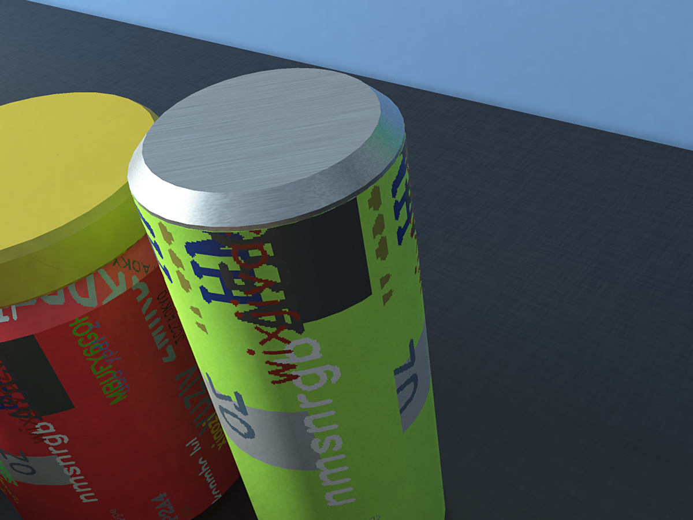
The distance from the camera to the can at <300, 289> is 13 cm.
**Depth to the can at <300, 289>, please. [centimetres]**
13

